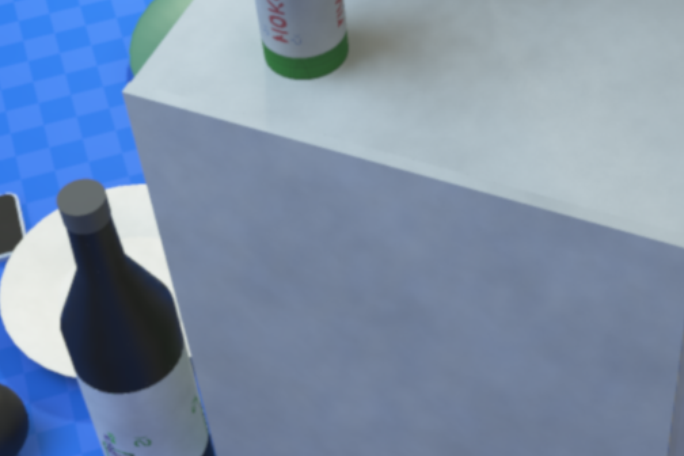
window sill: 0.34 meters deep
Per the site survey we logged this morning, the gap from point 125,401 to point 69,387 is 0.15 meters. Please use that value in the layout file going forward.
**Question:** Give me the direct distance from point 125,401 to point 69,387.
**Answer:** 0.15 meters

